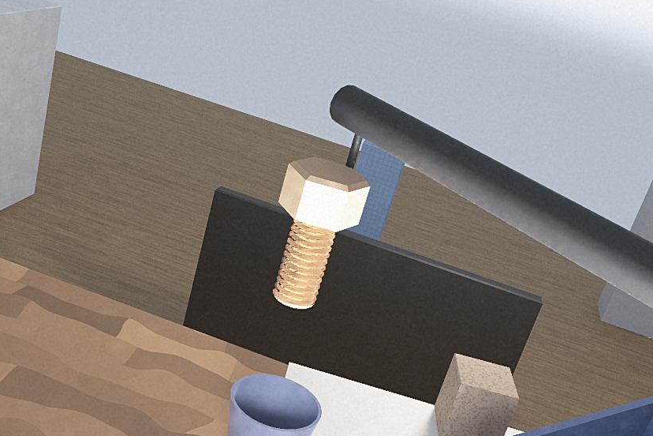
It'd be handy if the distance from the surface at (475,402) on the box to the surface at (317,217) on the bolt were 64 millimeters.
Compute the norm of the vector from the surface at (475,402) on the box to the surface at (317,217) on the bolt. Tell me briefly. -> Approximately 703 millimeters.
